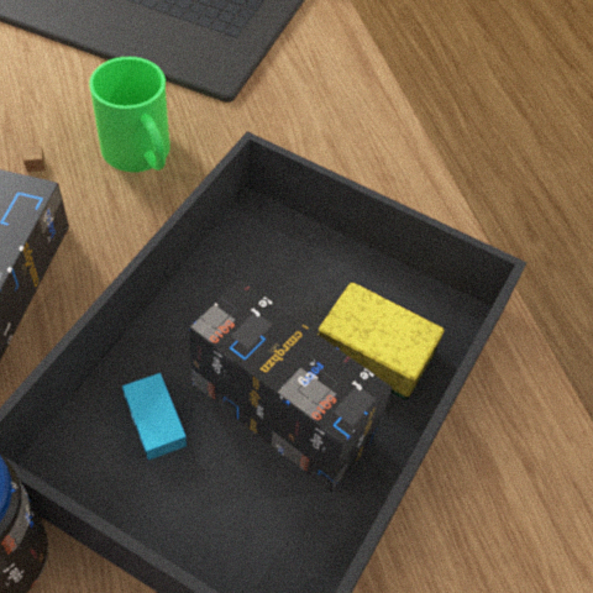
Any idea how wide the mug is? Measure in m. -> It measures about 0.07m.
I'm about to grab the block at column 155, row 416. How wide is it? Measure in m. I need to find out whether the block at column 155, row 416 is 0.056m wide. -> 0.034m, roughly.
